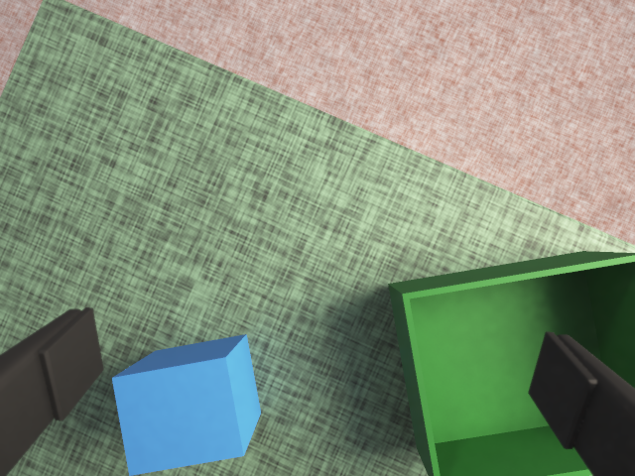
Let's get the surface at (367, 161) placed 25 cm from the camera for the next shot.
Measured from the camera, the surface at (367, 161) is 22 cm away.
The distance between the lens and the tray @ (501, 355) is 21 cm.
